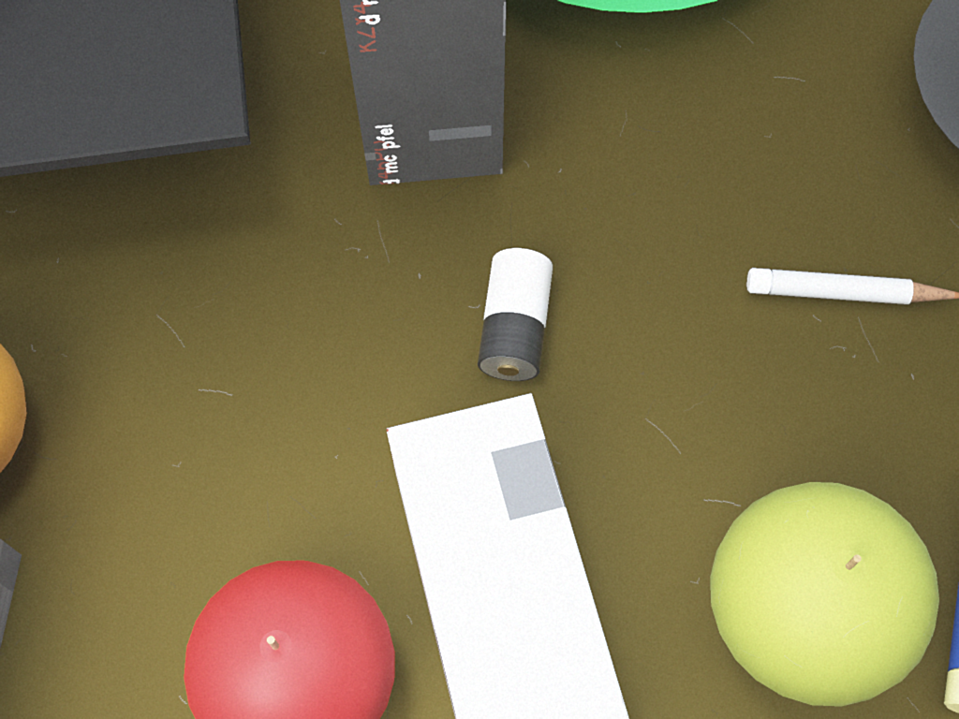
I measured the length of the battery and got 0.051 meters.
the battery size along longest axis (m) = 0.051
